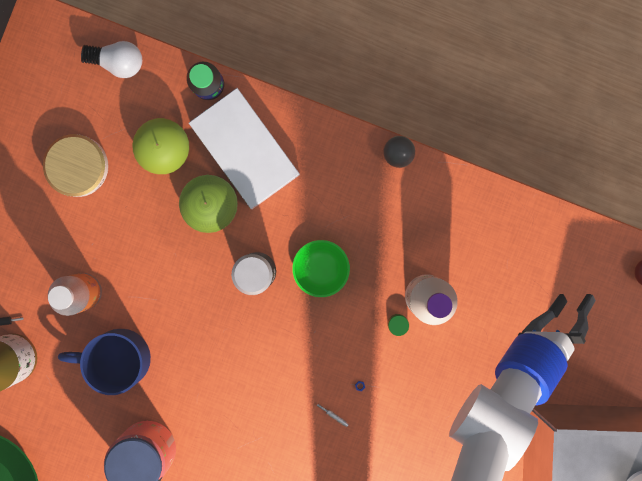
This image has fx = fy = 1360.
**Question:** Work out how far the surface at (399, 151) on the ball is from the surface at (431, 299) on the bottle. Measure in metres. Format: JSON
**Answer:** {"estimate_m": 0.27}

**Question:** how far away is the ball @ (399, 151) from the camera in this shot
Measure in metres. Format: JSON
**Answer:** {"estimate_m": 1.84}

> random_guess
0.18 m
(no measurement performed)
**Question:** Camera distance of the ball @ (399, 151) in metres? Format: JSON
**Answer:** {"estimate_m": 1.84}

